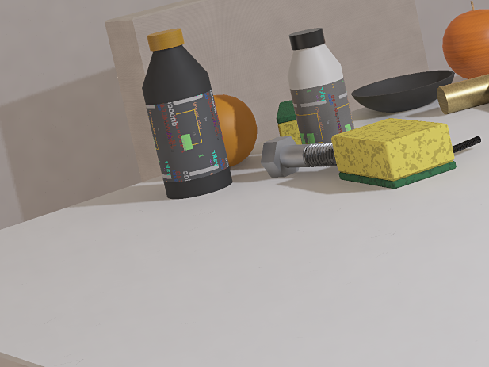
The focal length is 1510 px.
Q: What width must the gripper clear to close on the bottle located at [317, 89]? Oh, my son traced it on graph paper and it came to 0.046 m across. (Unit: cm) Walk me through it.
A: Actual span = 4.6 cm (as stated)
There's nothing to calculate: the width is 4.6 cm.
